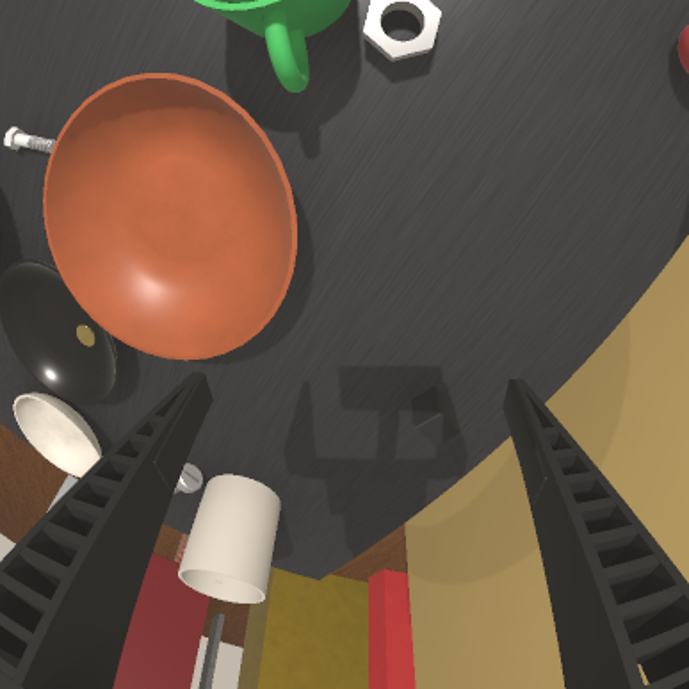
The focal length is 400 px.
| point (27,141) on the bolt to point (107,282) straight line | 0.132 meters |
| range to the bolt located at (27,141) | 0.206 meters |
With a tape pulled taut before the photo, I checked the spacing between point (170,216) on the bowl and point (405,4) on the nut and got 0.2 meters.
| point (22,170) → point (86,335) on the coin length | 0.154 meters |
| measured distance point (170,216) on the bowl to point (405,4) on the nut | 0.2 meters |
